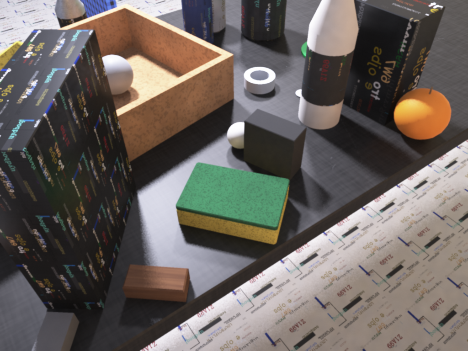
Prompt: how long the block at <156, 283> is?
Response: 6.1 cm

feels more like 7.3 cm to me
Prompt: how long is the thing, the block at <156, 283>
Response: 6.1 cm

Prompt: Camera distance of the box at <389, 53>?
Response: 52.8 cm

